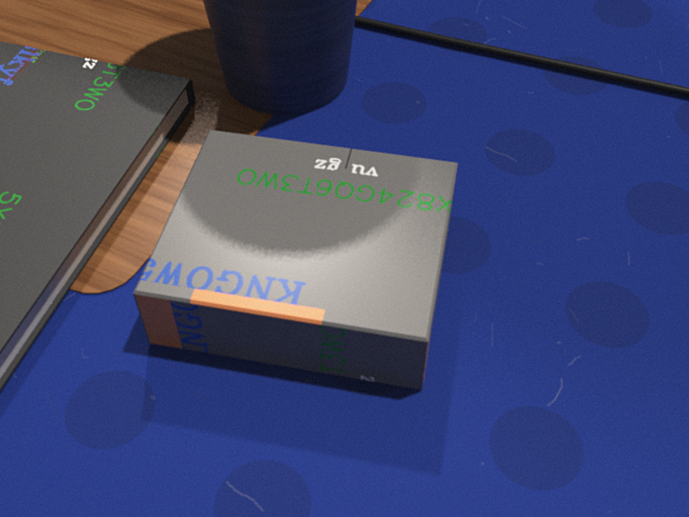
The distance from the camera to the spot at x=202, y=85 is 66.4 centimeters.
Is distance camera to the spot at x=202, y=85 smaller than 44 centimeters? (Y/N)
N
